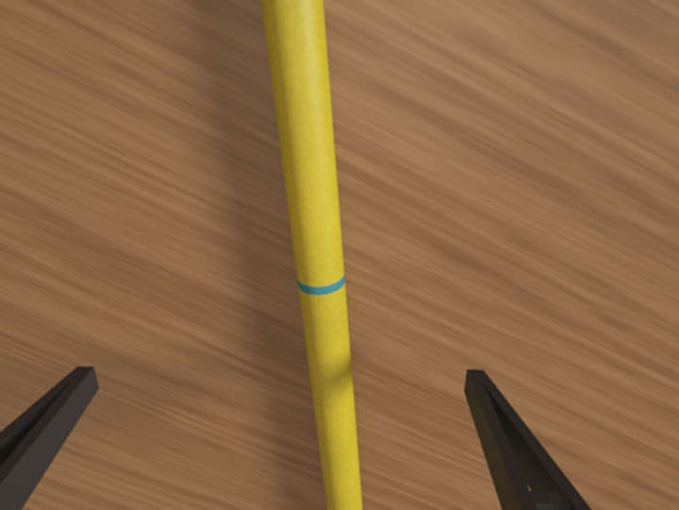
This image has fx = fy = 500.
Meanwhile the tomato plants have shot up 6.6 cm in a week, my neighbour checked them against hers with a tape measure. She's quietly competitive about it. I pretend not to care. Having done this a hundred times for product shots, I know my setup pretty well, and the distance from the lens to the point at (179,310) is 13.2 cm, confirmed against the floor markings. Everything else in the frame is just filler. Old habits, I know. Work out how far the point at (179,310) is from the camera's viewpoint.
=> 13.2 cm
